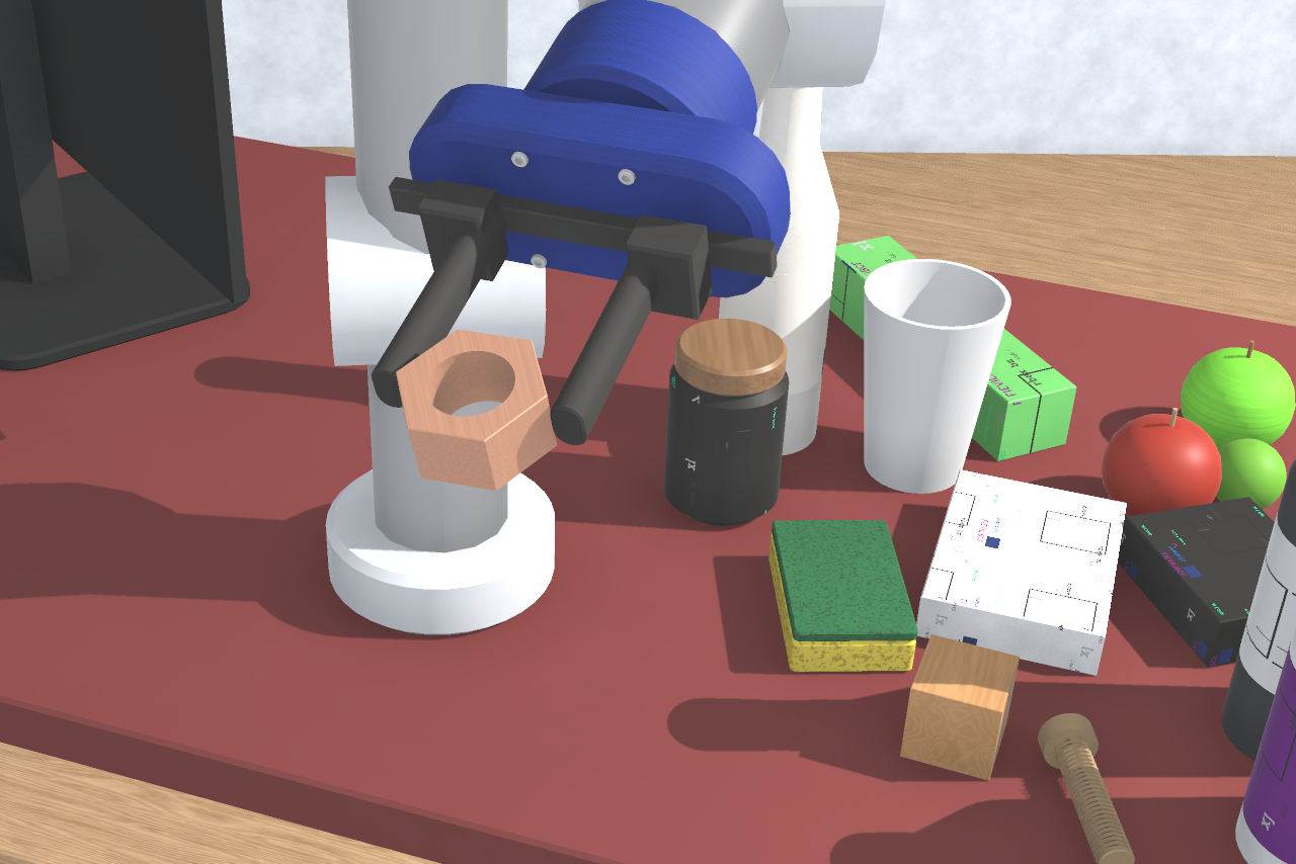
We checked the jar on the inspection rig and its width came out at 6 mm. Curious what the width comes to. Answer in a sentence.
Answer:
Roughly 6 cm. The 6 mm figure must have the wrong number or unit.
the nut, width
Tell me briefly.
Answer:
The nut: about 3.8 cm.
